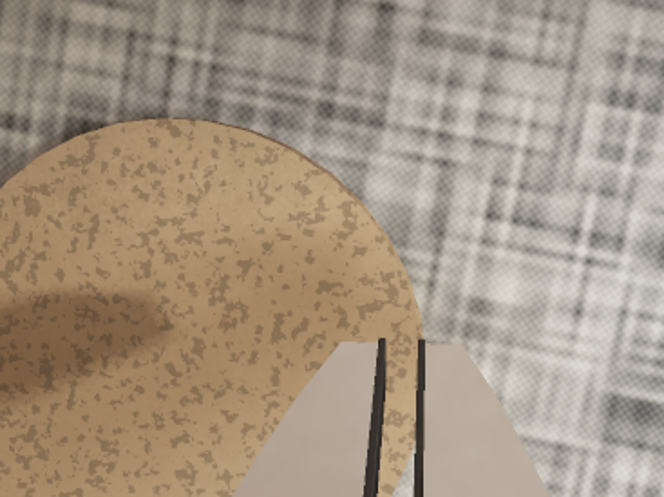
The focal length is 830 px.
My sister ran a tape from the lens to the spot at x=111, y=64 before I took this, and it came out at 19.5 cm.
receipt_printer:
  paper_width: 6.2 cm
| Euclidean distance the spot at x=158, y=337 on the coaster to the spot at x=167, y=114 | 5.1 cm. |
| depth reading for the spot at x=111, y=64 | 19.5 cm. |
